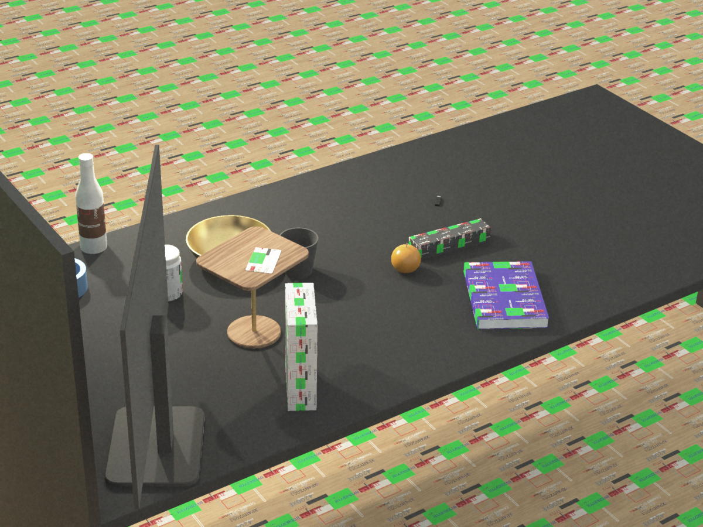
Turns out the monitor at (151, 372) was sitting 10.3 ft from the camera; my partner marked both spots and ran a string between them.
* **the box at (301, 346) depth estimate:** 10.9 ft
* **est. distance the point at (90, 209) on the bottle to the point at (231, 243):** 1.7 ft
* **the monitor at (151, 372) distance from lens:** 10.3 ft
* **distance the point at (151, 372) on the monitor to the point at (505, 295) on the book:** 3.5 ft
